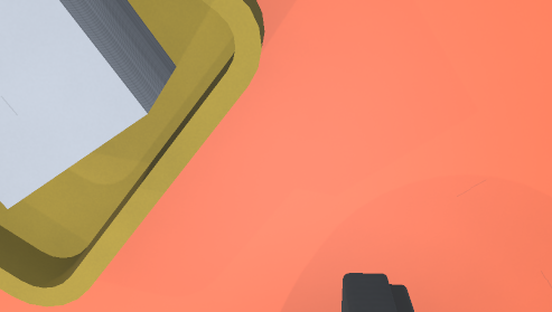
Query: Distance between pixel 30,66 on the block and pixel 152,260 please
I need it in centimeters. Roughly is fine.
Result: 10cm
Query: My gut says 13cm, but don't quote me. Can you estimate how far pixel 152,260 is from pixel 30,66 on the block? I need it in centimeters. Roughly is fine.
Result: 10cm
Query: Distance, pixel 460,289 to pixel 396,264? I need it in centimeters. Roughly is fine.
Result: 3cm
